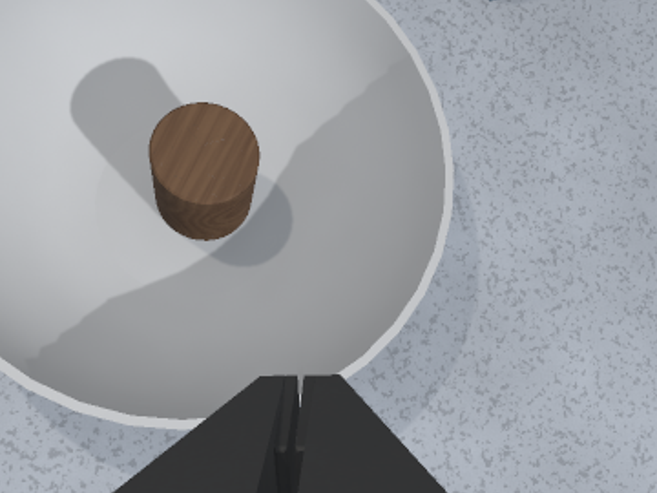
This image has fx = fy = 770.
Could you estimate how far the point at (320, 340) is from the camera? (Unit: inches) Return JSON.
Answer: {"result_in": 10.7}
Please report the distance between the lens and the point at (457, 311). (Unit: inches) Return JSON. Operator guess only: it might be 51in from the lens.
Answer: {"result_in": 12.3}
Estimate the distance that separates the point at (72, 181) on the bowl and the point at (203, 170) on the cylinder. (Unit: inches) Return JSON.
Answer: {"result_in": 2.5}
